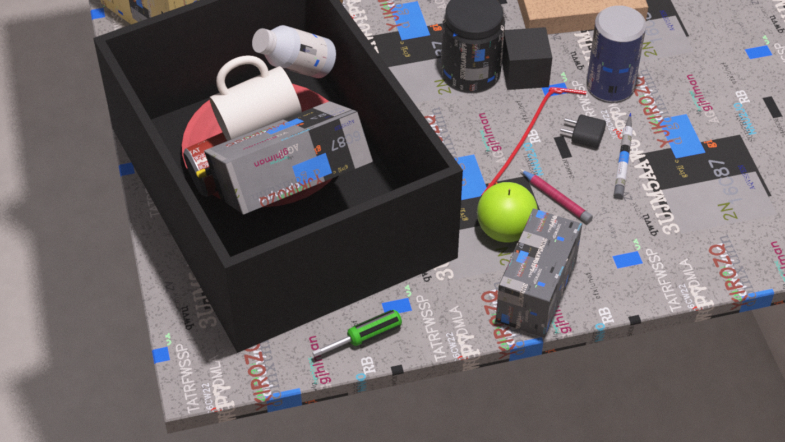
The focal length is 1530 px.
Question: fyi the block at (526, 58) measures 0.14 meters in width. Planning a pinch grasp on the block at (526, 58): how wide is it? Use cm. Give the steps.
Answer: True size = 14.0 cm (given)
No estimate is needed, so the answer is 14.0 cm.
